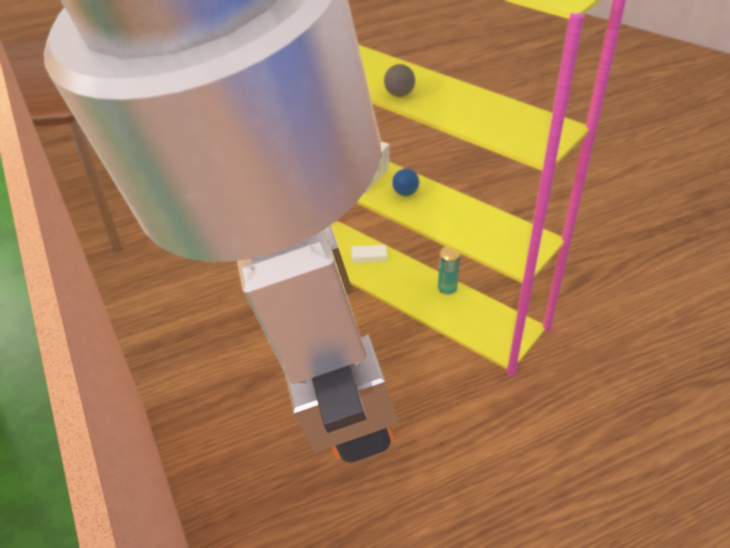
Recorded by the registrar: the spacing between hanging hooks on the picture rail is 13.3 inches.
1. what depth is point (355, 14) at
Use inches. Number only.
126
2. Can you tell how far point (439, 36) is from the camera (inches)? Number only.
119.3
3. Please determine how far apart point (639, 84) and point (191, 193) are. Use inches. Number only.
111.9
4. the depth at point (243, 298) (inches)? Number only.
77.3
